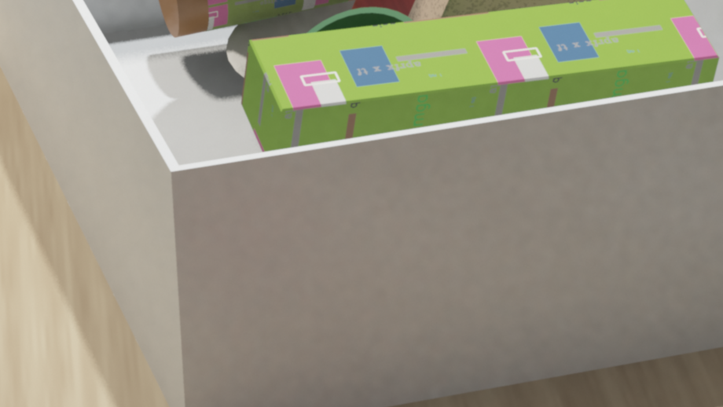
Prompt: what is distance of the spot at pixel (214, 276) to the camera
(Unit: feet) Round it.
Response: 4

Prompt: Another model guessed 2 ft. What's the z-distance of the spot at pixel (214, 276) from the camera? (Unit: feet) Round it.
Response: 4

